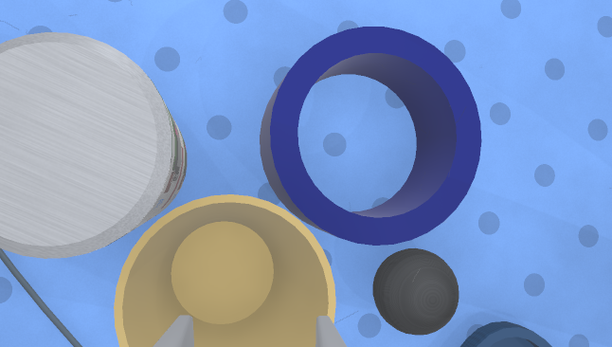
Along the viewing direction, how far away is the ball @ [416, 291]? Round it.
about 10 inches
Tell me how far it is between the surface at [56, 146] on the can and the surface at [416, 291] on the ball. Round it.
about 7 inches
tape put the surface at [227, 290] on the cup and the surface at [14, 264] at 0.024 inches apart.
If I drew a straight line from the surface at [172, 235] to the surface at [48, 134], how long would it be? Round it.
about 4 inches
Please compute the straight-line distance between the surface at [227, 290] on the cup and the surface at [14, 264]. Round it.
About 4 inches, going by the photo. Is 0.024 inches a typo?
